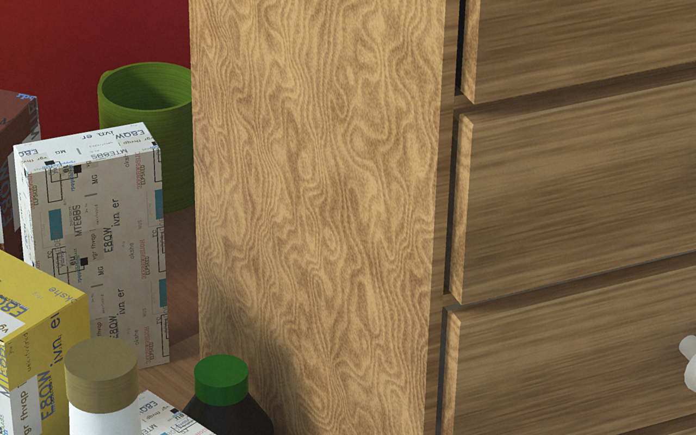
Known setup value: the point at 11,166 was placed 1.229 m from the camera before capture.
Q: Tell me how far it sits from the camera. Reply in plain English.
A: 1.229 m from the camera.
